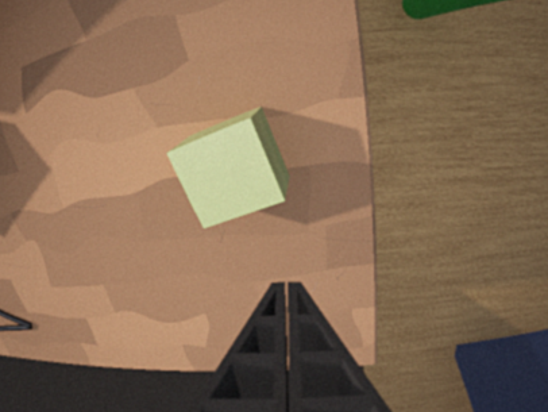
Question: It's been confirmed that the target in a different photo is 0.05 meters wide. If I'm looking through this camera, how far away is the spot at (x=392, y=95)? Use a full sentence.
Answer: Relative to the camera, the spot at (x=392, y=95) sits at a depth of 1.035 meters.

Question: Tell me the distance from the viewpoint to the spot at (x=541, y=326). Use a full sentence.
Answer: Relative to the camera, the spot at (x=541, y=326) sits at a depth of 1.293 meters.

